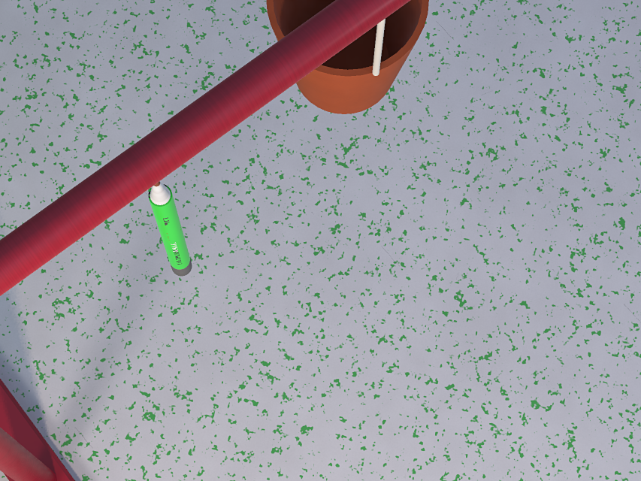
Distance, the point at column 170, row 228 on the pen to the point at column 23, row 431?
About 0.334m.

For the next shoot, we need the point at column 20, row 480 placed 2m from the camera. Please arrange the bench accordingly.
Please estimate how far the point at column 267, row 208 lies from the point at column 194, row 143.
Around 0.42m.

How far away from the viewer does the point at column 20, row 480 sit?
It's roughly 0.916m from the lens.

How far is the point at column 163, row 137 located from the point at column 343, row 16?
~0.081m

